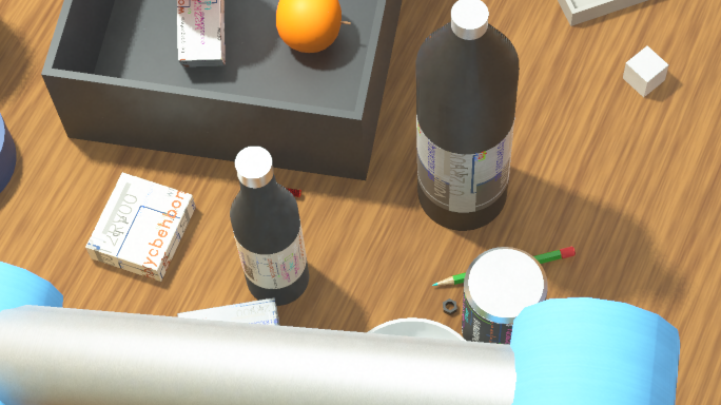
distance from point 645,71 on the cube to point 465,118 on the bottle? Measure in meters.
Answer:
0.31 m
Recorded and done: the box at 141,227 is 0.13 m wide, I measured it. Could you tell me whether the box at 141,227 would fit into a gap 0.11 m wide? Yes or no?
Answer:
no
